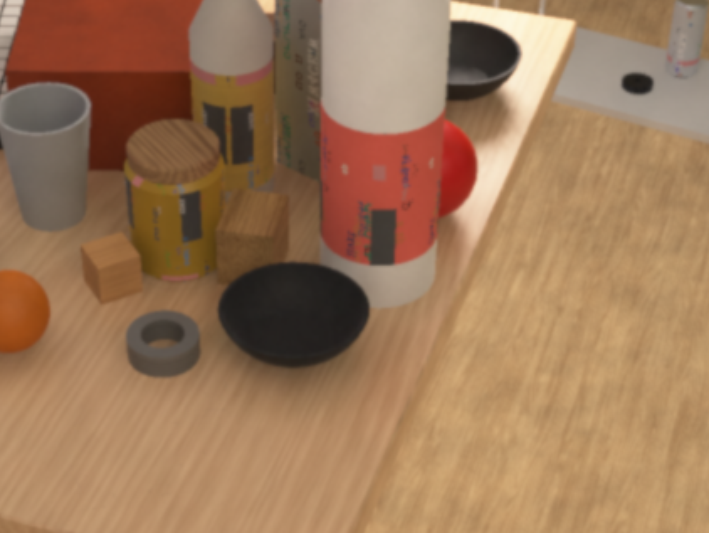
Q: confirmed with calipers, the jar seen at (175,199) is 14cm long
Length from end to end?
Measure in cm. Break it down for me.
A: Real size ≈ 14.0 cm (as stated)
So the length is 14.0 cm.
